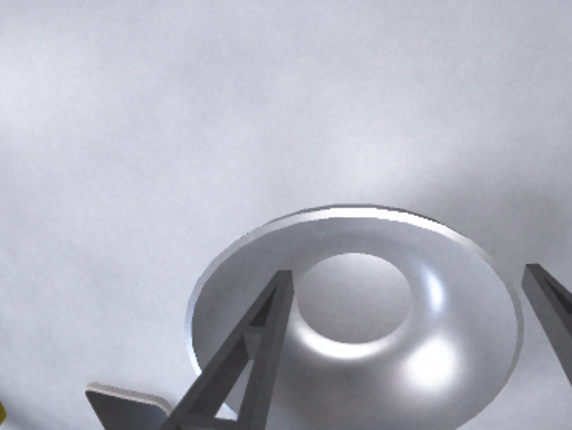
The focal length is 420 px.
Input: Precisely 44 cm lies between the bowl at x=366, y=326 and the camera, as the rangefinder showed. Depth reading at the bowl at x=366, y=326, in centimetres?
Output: 44
